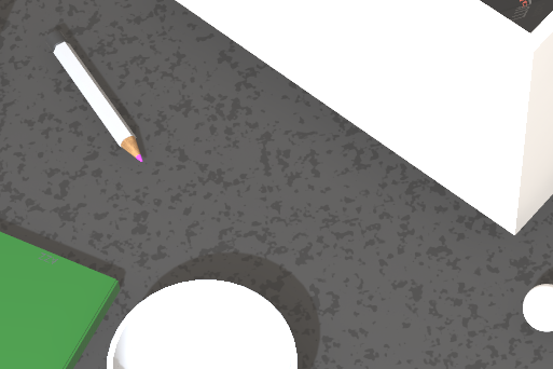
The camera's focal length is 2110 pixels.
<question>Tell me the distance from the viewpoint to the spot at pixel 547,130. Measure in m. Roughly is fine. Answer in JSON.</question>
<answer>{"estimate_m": 1.06}</answer>
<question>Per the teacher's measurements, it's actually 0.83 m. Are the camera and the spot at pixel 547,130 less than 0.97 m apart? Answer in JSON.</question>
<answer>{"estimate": true}</answer>
